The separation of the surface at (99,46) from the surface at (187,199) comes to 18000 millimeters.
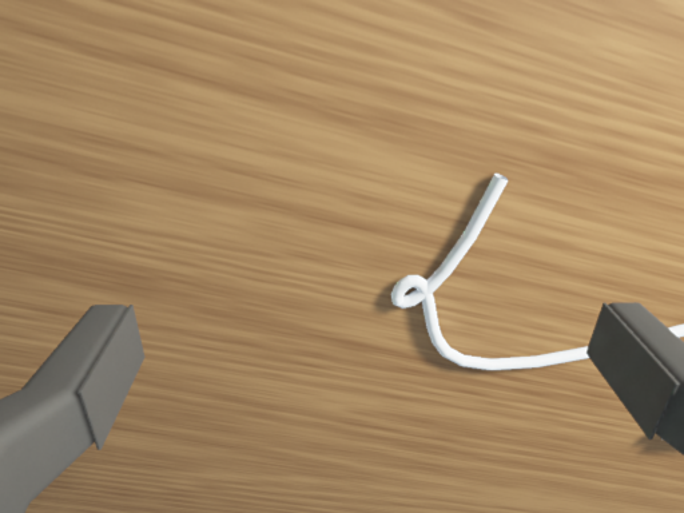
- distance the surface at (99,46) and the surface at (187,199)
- 18000 millimeters can't be right. It looks like about 64 millimeters.
